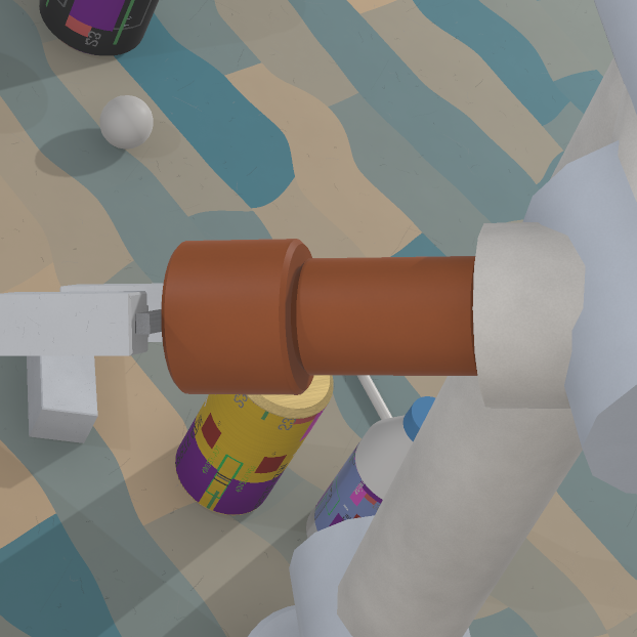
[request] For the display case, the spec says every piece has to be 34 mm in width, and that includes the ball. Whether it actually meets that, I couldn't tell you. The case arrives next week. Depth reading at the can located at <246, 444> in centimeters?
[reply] 118.8 cm
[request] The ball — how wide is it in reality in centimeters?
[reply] 3.9 cm
